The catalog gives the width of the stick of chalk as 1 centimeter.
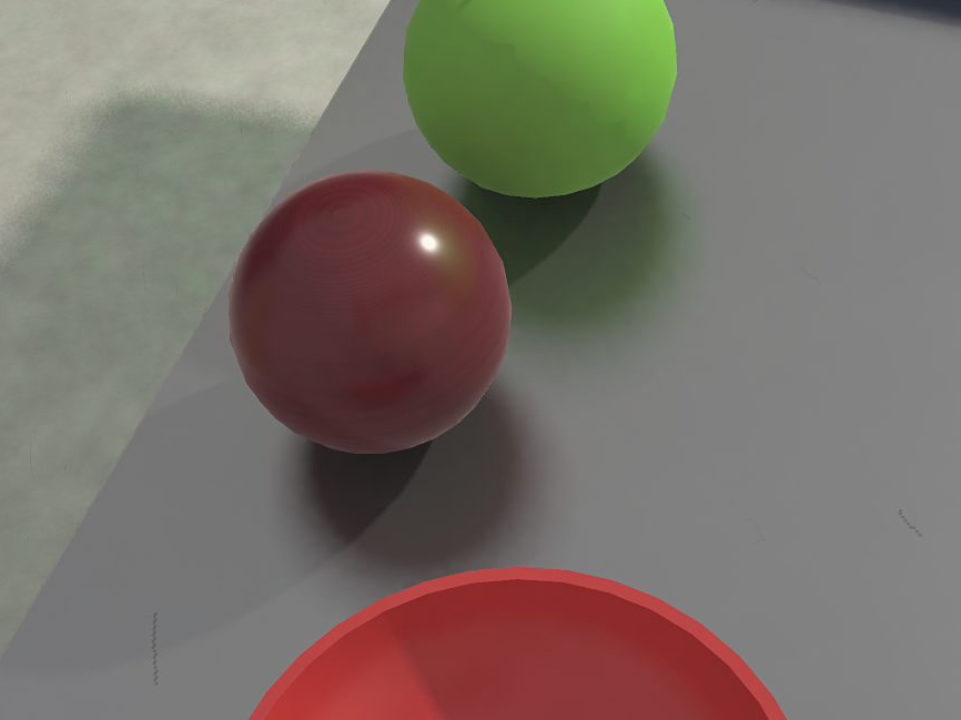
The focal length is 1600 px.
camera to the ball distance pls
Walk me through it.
Physical size ~ 6.4 cm
Endpoints: (229, 311), (511, 311)
Apparent size = 511 - 229 = 282 px
Depth = focal length * physical size / apparent size = 1600 * 6.4 / 282 = 36.3 cm
